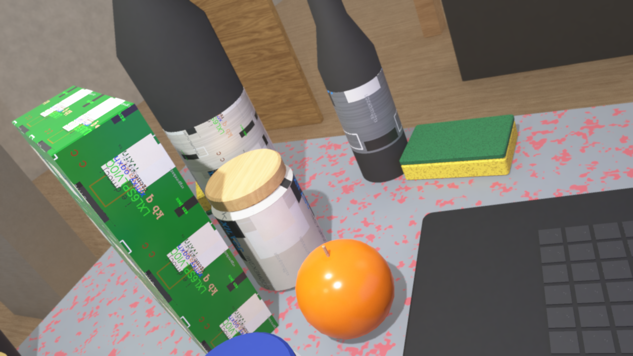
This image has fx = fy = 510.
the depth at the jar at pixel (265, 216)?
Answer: 425 mm
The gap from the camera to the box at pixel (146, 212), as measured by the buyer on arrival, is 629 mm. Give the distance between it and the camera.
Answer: 629 mm
